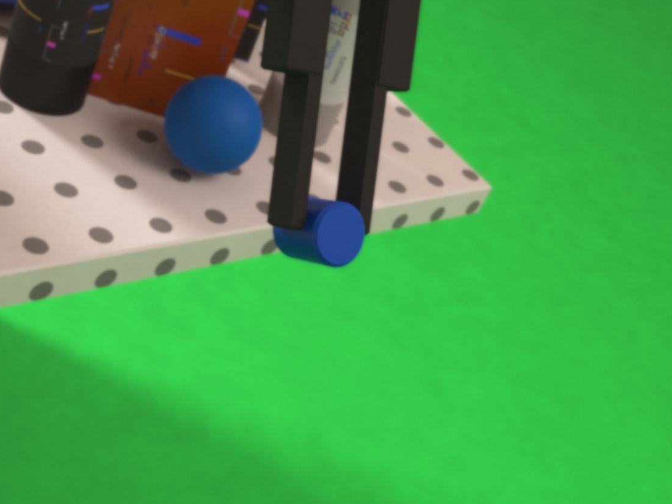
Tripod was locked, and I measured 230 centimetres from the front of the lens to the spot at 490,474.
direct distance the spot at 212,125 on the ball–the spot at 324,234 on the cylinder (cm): 40
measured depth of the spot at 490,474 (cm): 230
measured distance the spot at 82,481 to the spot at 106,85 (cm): 108
